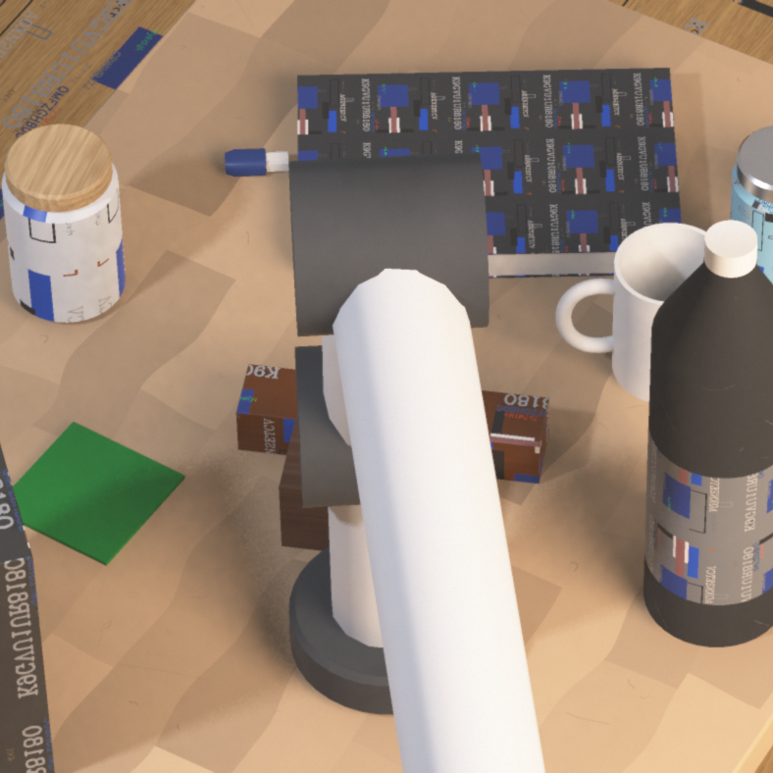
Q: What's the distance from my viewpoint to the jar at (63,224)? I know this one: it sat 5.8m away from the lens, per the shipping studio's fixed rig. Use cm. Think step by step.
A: Depth = 580.0 cm (as stated)
There's nothing to calculate: the depth is 580.0 cm.
